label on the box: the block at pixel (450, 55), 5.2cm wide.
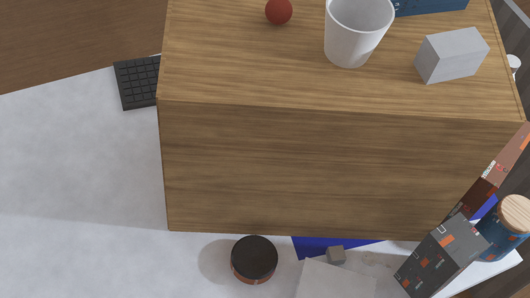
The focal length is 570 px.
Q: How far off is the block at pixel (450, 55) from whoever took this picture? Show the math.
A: Real span = 5.2 cm (from the question)
Opposite edges: (446, 31), (456, 78)
Span in pixels = √((456 − 446)² + (78 − 31)²) = 48 px
Distance = focal length × real span / span in pixels = 570 × 5.2 / 48 = 61.8 cm
